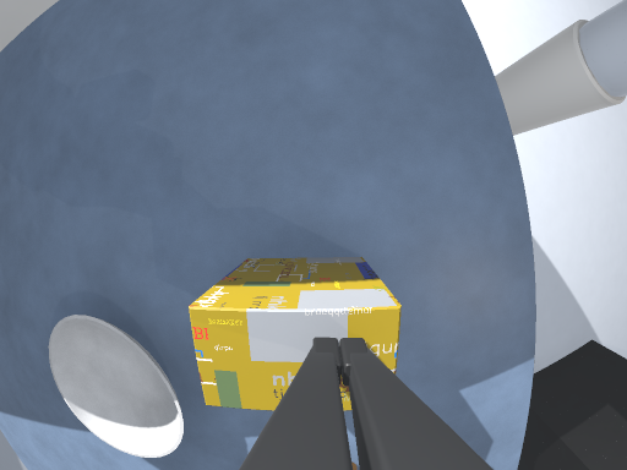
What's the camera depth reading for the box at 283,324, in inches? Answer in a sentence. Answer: Relative to the camera, the box at 283,324 sits at a depth of 4 in.
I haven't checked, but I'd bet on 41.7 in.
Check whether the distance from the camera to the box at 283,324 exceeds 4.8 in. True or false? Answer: false
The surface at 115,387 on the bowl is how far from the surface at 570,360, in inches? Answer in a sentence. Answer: A straight line from the surface at 115,387 on the bowl to the surface at 570,360 would be 58.4 in long.
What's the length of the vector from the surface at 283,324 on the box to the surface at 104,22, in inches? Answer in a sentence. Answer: Between the surface at 283,324 on the box and the surface at 104,22, the distance is 11.7 in.
